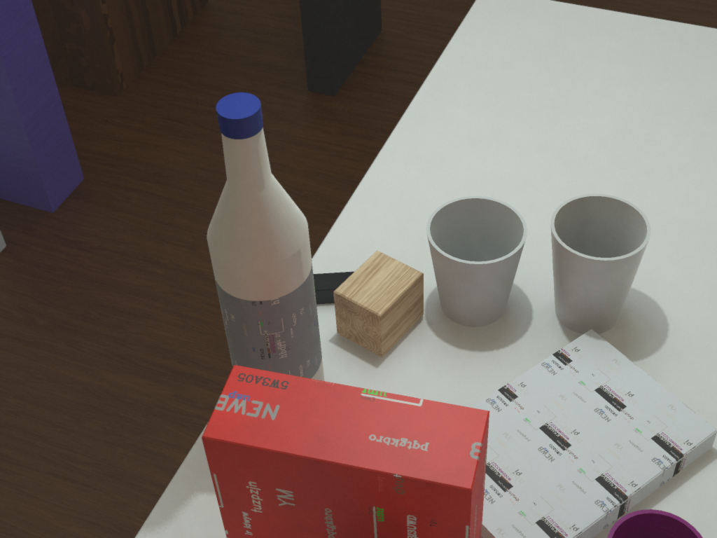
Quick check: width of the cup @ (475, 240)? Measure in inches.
~3 inches

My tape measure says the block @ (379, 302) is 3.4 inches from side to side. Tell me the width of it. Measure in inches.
3.4 inches

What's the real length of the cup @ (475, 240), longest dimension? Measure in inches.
~4.5 inches

